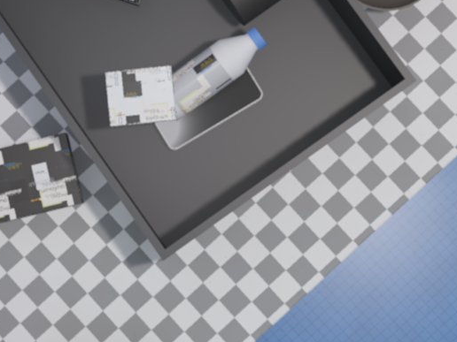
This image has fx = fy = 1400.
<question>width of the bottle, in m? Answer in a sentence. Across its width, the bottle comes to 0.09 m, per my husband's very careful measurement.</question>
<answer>The bottle has a width of 0.09 m.</answer>
